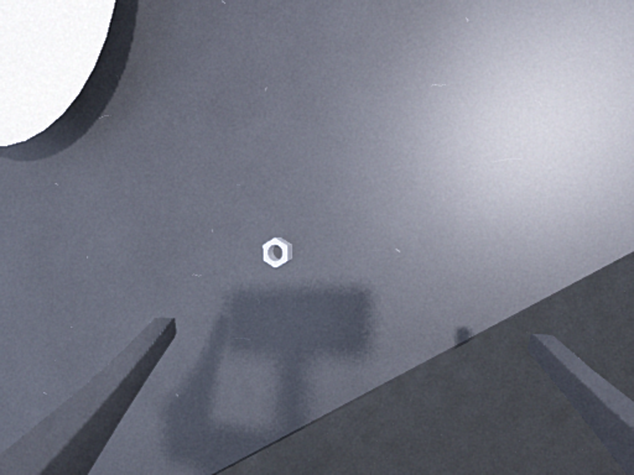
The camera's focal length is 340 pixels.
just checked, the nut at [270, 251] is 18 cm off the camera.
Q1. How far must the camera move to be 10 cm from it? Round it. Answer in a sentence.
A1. That would be 8 cm.

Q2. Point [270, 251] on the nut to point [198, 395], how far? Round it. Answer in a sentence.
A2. Taking depth into account, point [270, 251] on the nut and point [198, 395] are 10 cm apart.

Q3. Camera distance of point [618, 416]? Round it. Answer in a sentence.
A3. The camera depth at point [618, 416] is 7 cm.

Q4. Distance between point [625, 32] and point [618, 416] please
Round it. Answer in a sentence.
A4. Taking depth into account, point [625, 32] and point [618, 416] are 14 cm apart.

